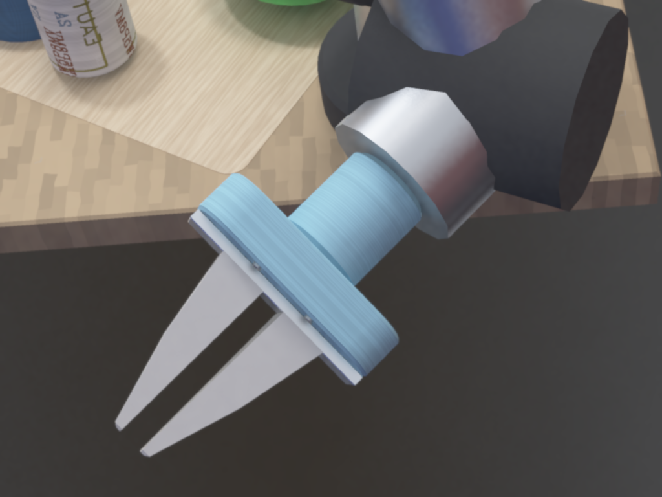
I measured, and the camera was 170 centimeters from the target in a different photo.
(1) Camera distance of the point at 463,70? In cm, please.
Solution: 61 centimeters
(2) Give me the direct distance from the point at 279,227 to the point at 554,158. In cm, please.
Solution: 12.8 centimeters
